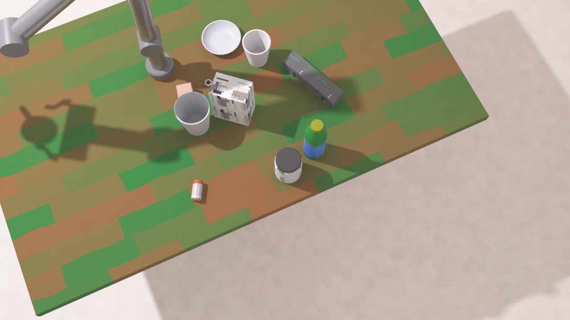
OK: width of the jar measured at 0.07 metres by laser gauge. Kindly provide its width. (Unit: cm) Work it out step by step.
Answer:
Actual size ≈ 7.0 cm (your figure)
So the width is 7.0 cm.
